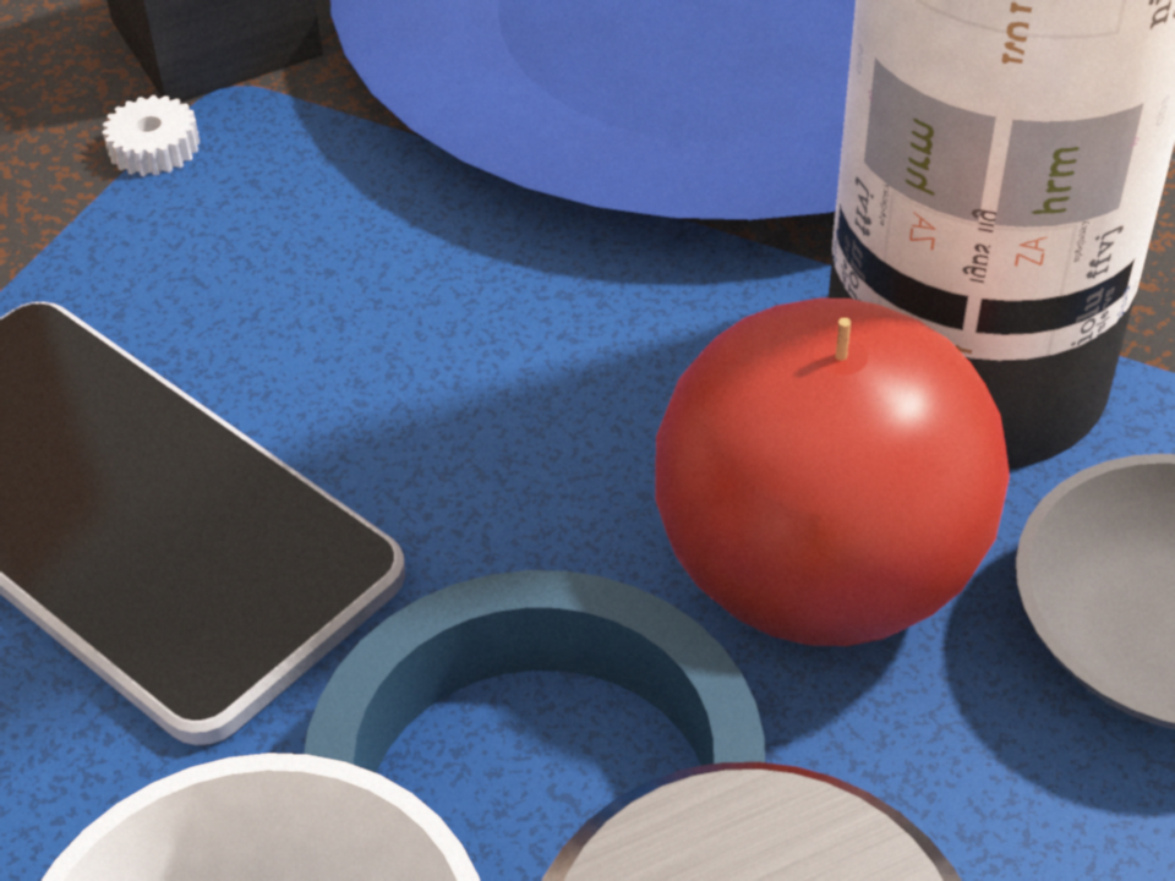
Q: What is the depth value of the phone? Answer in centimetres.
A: ~47.3 centimetres
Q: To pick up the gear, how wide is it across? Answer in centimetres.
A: ~2.6 centimetres
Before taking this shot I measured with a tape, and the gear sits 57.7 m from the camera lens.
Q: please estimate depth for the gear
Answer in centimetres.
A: That 57.7 m doesn't fit this picture. I'd estimate 57.7 centimetres.
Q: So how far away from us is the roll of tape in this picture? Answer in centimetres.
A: ~44.4 centimetres
